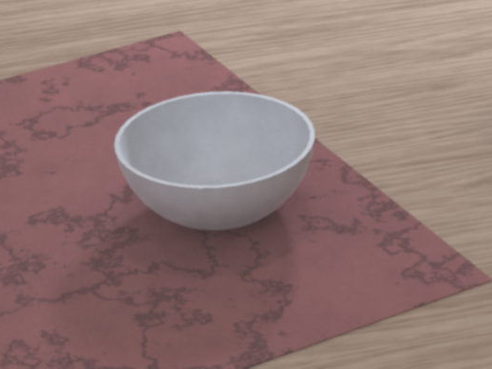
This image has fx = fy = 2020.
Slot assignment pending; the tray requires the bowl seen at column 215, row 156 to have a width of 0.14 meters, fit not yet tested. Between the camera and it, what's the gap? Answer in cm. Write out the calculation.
True size ≈ 12.1 cm
Edge pixels: (118, 160), (309, 160)
Size in pixels = 309 - 118 = 191 px
Depth = focal length × true size / size in pixels = 2020 × 12.1 / 191 = 128.0 cm
